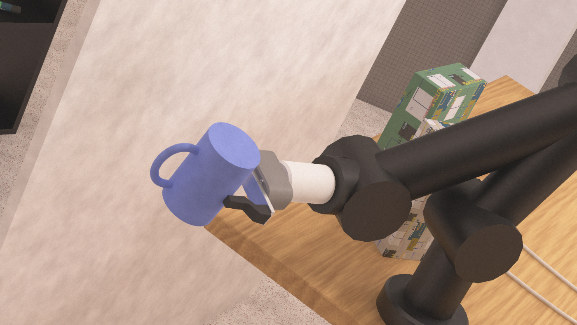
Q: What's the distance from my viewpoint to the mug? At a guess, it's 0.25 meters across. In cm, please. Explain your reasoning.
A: Physical span ≈ 12.2 cm
Edges: (168, 207), (235, 126)
Span in pixels = sqrt((235 - 168)^2 + (207 - 126)^2) = 105 px
Focal length ≈ 1310 px
Depth = focal length * physical span / span in pixels = 1310 * 12.2 / 105 = 152.2 cm
